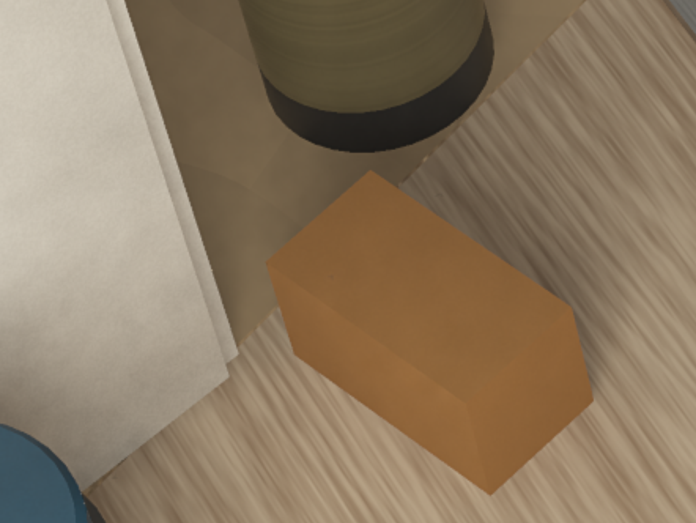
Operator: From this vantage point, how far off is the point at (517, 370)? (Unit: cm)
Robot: 113.5 cm, roughly.
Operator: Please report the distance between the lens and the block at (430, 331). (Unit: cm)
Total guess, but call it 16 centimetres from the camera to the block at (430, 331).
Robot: Estimated at 114.1 cm.
